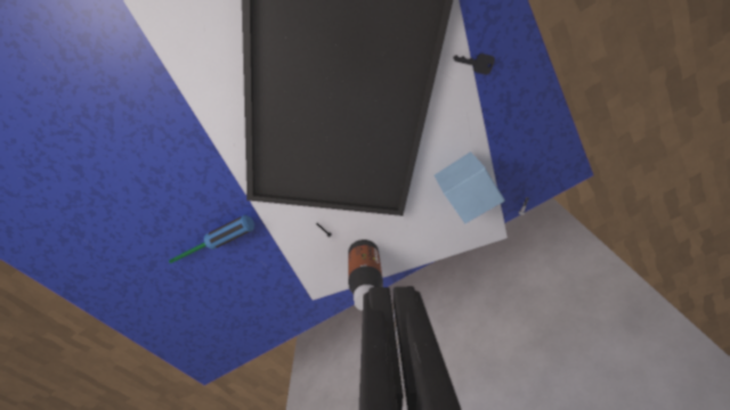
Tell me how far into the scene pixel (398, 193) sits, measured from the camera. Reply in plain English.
Roughly 443 millimetres from the viewpoint.
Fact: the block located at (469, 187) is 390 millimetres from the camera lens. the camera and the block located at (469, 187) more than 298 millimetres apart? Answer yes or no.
yes
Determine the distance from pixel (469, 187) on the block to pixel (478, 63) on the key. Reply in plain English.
Straight line: 135 millimetres.
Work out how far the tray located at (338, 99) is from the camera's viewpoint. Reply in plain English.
384 millimetres from the camera.
